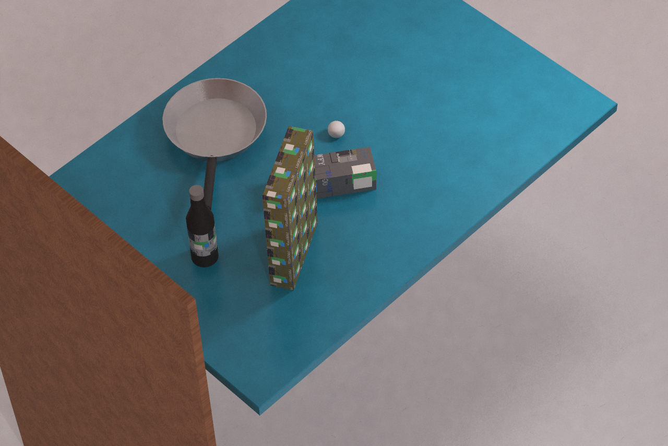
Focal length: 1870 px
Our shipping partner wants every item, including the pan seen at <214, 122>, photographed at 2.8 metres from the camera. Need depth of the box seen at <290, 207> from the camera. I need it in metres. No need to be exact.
3.8 metres
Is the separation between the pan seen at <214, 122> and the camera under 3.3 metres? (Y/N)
N
